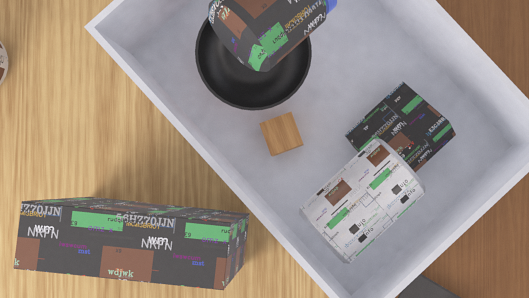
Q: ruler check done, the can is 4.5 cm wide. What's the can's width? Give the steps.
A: Actual span = 4.5 cm (as stated)
So the width is 4.5 cm.
